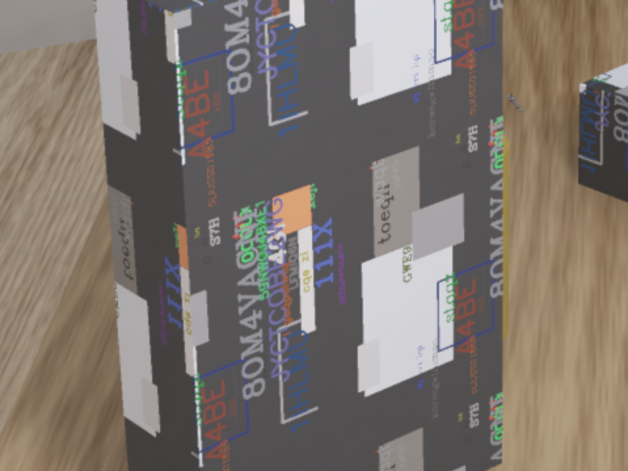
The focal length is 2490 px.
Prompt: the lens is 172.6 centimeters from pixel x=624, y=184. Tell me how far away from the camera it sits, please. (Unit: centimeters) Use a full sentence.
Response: The distance between the lens and pixel x=624, y=184 is 172.6 cm.

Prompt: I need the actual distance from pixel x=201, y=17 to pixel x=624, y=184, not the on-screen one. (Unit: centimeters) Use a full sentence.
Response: Measured in 3D, the distance from pixel x=201, y=17 to pixel x=624, y=184 is 61.3 cm.

